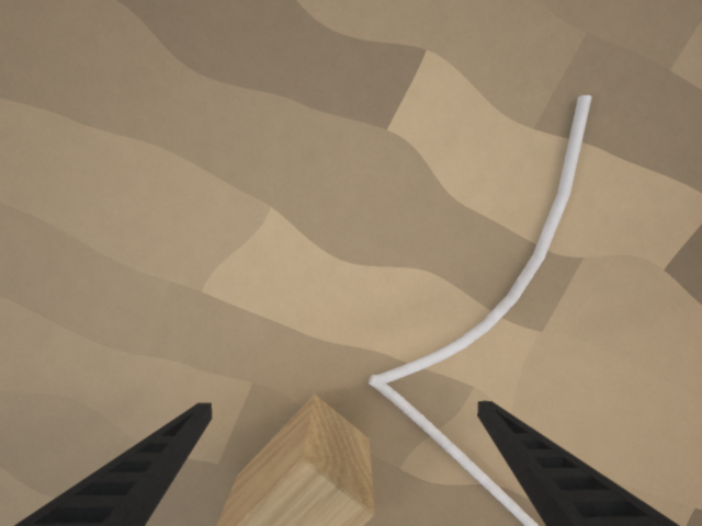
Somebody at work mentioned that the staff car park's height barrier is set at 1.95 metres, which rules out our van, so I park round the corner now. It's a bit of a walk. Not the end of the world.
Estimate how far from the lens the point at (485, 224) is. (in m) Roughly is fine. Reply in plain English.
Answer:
Close to 0.16 metres.
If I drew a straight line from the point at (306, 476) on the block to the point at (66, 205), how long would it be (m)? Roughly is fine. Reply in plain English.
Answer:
The distance is about 0.15 metres.
